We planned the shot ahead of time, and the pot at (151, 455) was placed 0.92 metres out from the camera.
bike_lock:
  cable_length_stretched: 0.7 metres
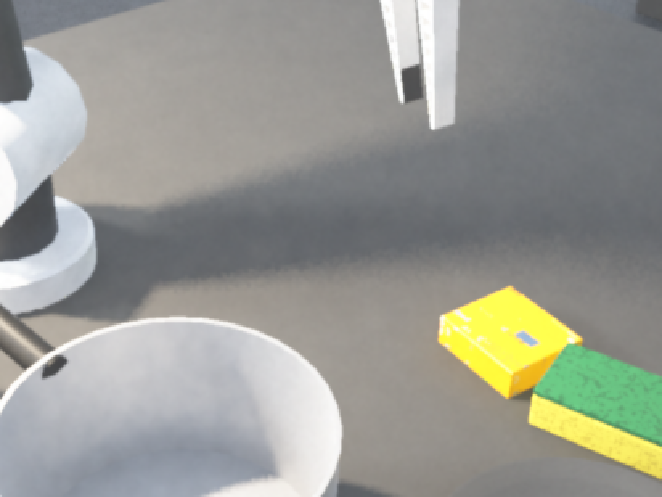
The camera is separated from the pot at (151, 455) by 0.92 metres.
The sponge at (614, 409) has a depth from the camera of 0.93 metres.
